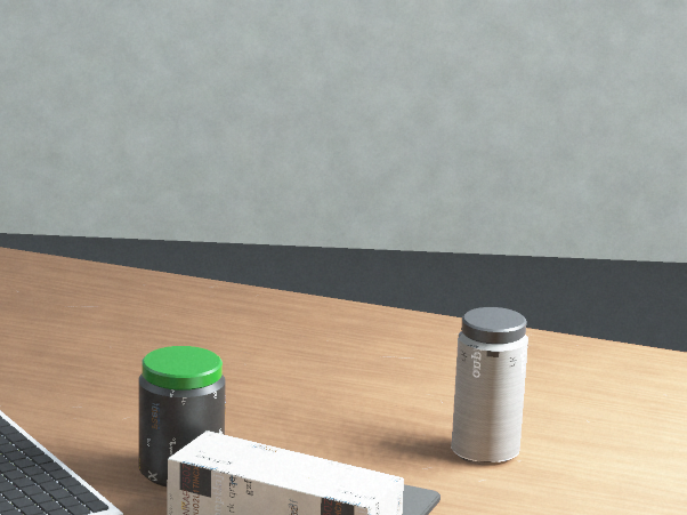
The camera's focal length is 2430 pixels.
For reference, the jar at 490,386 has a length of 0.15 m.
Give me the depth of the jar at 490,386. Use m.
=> 2.31 m
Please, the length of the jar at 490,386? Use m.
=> 0.15 m
